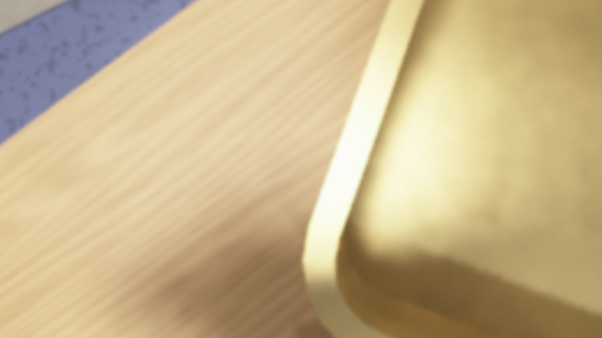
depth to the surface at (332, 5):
21.2 centimetres
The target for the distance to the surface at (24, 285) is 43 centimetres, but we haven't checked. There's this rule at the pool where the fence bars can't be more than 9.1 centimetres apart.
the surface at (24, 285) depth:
22.5 centimetres
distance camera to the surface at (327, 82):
21.3 centimetres
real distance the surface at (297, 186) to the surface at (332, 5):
5.3 centimetres
